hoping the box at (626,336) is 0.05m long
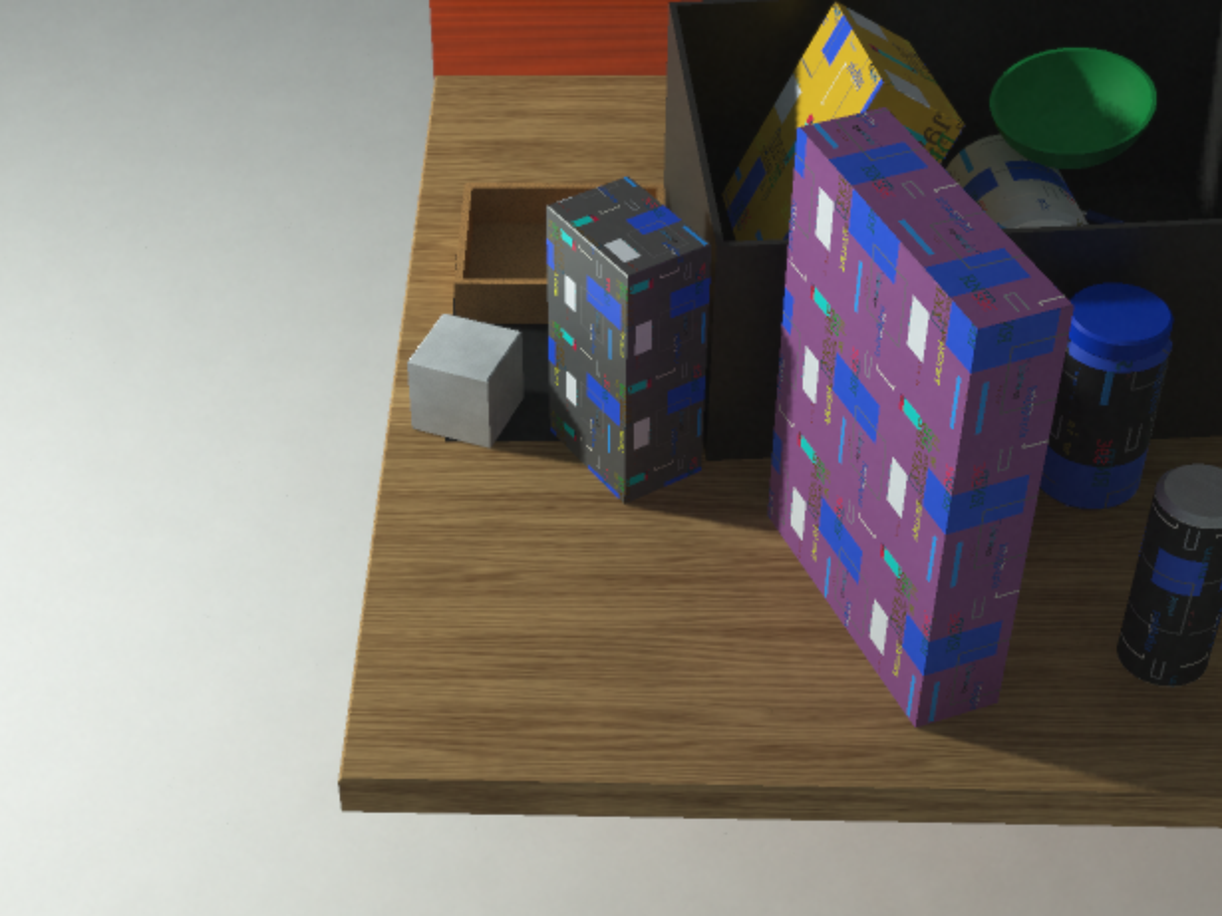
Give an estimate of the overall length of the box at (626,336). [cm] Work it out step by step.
Distance ≈ 136.8 cm
Edge pixels: (628, 177), (628, 501)
Span in pixels = 501 - 177 = 324 px
Focal length ≈ 2160 px
True span = distance * span in pixels / focal length = 136.8 * 324 / 2160 = 20.5 cm
